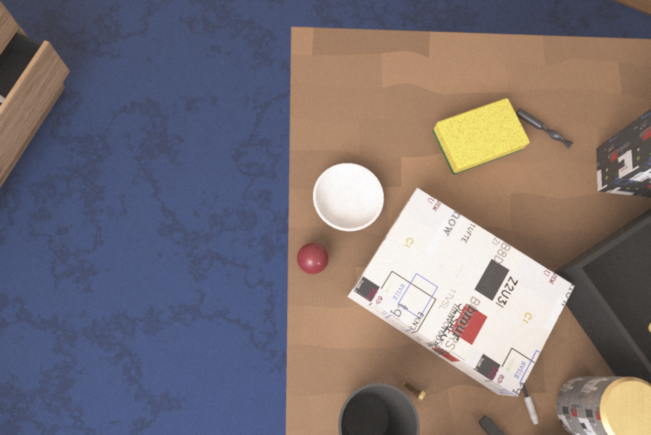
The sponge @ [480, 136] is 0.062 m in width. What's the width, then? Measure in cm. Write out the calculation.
Real size ~ 6.2 cm, as given
There's nothing to calculate: the width is 6.2 cm.
